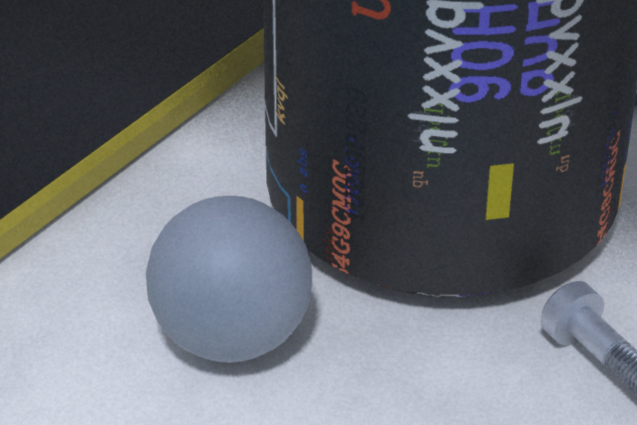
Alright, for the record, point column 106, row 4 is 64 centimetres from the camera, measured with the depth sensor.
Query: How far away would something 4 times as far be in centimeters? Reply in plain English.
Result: It works out to 256 centimetres.
